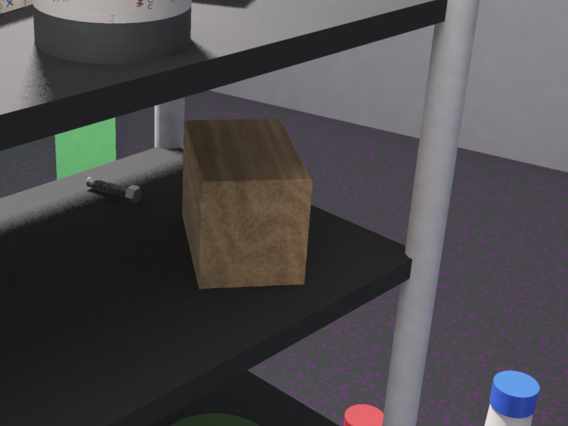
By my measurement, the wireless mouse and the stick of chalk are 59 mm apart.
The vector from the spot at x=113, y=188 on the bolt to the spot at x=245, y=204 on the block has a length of 131 mm.
